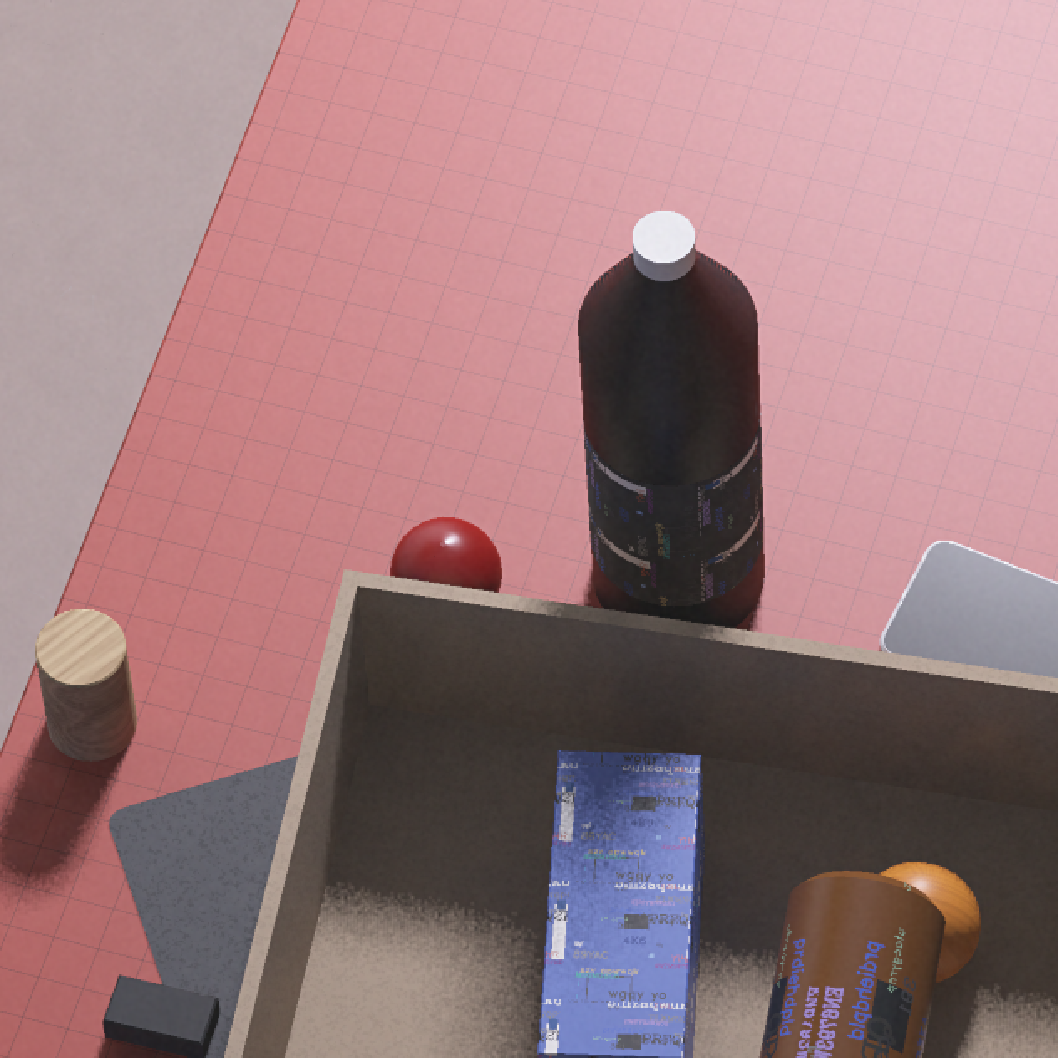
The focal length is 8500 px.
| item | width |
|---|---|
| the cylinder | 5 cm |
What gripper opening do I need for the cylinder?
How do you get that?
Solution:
Real span ≈ 5.0 cm, as given
Answer: 5.0 cm
